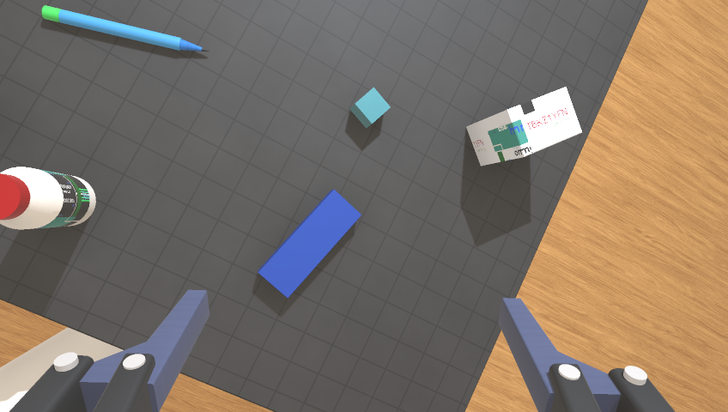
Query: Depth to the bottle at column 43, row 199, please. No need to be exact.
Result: 32 cm
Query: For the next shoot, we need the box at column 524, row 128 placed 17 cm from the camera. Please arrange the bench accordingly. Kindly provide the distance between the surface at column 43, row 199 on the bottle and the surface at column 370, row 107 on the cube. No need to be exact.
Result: 27 cm
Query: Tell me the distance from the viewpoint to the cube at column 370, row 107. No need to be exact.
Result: 43 cm
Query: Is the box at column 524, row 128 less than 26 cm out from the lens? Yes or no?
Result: no
